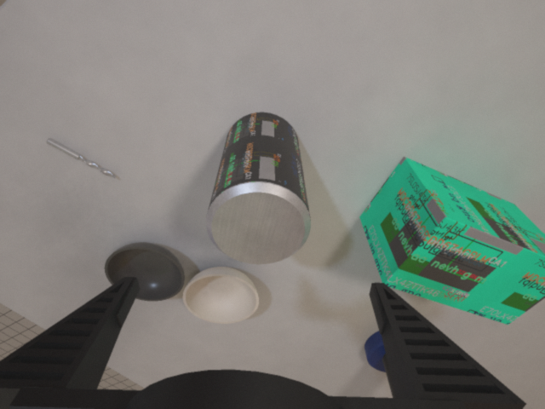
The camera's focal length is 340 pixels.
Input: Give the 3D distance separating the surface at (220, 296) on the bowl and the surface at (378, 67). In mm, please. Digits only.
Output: 309
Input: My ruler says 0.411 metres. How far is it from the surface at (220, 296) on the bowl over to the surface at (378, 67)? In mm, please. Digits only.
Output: 411
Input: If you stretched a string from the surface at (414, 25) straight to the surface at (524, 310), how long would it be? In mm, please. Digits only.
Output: 346
